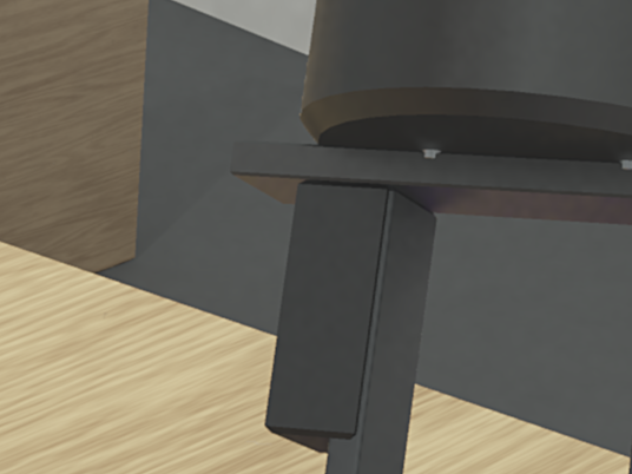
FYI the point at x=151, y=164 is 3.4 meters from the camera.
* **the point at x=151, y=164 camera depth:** 3.4 meters.
